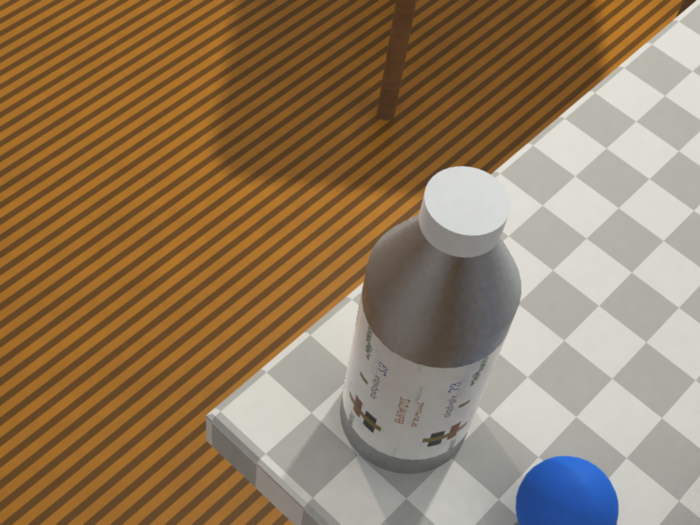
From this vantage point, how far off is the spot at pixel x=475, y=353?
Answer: Around 42.8 cm.
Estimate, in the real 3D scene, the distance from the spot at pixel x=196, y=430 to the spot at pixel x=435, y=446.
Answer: Around 96.1 cm, point to point.
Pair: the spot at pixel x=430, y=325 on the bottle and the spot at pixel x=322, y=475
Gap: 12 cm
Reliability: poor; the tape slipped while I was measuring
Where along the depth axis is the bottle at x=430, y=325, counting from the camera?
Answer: The depth is 41.5 cm.
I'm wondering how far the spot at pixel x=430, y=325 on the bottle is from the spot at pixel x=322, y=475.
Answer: About 12.3 cm apart.
